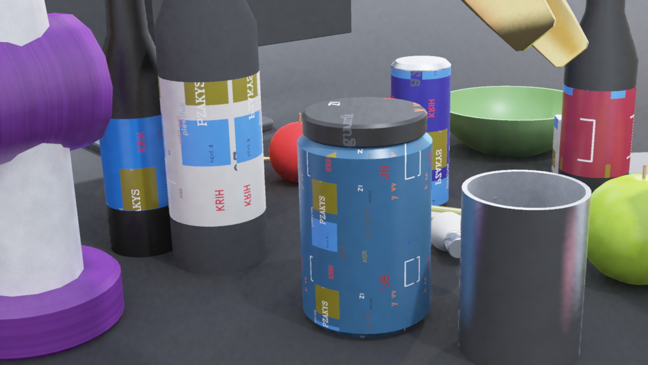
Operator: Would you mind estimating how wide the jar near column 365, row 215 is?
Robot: 8.5 cm.
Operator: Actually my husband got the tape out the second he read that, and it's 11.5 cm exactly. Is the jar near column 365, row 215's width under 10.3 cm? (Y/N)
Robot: N.
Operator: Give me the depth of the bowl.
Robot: 142.6 cm.
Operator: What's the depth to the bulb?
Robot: 93 cm.
